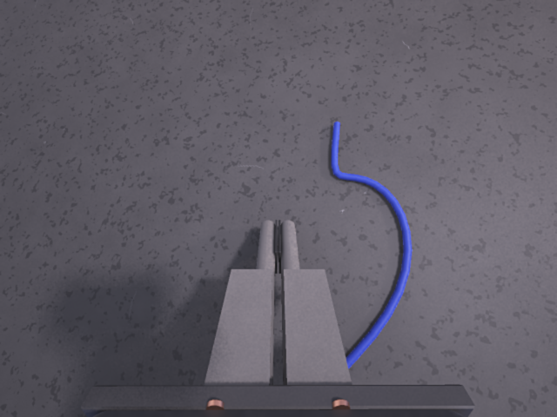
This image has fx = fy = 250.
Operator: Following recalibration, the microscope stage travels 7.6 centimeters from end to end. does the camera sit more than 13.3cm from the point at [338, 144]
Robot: yes
